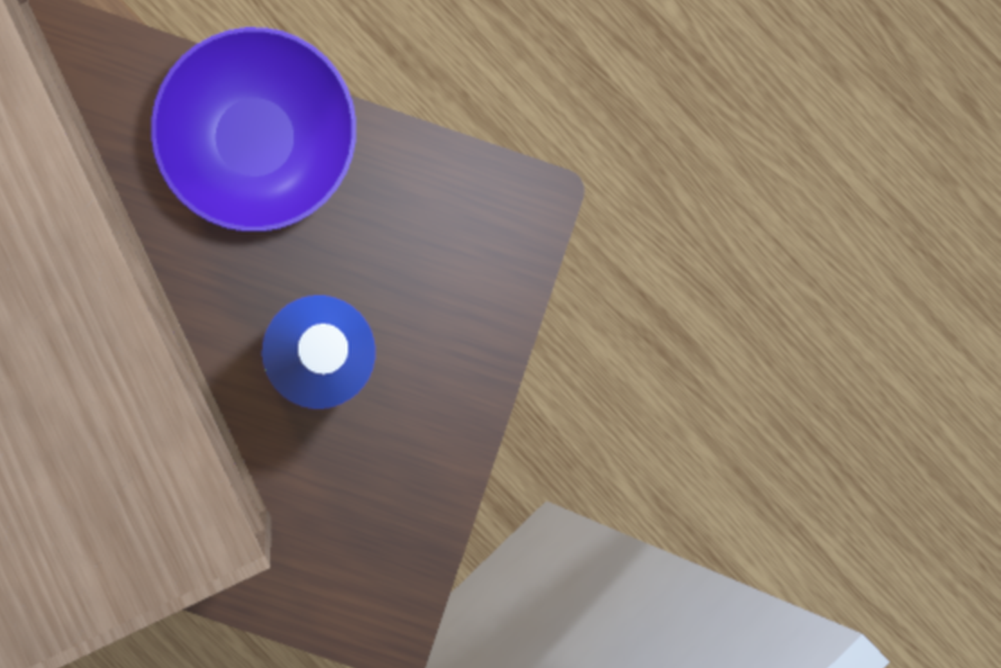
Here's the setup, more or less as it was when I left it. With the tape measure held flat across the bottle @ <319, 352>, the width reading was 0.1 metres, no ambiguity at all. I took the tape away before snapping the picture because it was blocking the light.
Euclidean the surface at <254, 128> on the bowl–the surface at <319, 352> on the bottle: 0.48 metres
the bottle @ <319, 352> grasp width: 0.1 metres
